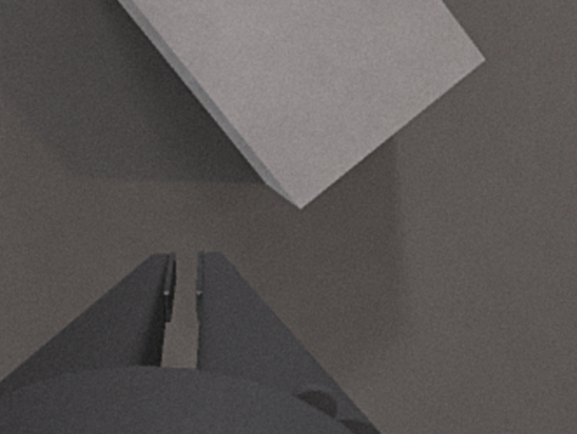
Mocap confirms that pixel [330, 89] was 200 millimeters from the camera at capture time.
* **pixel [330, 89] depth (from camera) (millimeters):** 200
